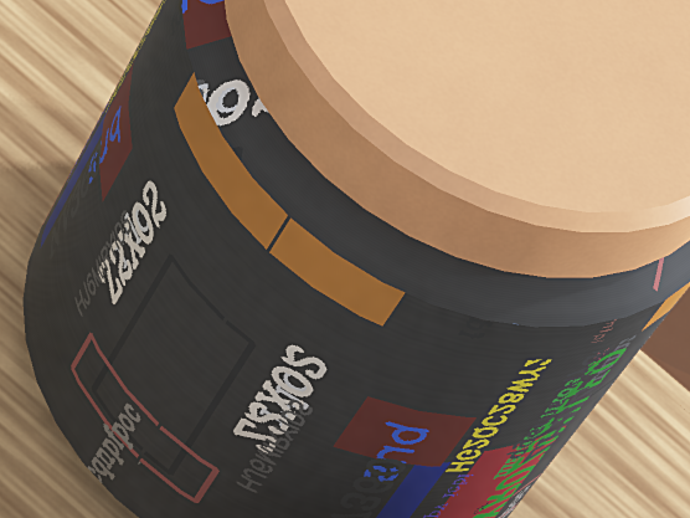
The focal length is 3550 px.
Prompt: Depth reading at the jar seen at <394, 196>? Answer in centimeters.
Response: Approximately 48.8 cm.

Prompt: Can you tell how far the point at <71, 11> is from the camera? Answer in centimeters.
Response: About 61.5 cm.

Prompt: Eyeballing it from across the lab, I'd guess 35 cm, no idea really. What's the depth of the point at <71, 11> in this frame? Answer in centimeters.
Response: The point at <71, 11> sits about 61.5 cm away.

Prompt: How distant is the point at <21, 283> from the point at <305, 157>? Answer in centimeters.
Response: 9.7 cm or so.

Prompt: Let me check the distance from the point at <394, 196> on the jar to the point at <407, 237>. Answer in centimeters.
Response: Straight line: 0.9 cm.

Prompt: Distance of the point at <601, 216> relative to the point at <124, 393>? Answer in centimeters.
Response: The distance is about 8.7 cm.

